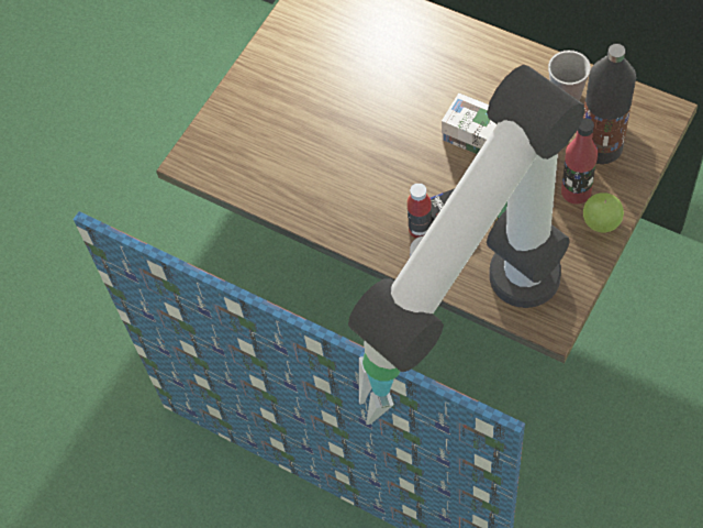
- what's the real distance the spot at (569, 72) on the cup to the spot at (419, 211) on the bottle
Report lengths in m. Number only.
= 0.5
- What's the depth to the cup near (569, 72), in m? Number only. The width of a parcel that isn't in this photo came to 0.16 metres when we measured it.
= 2.8
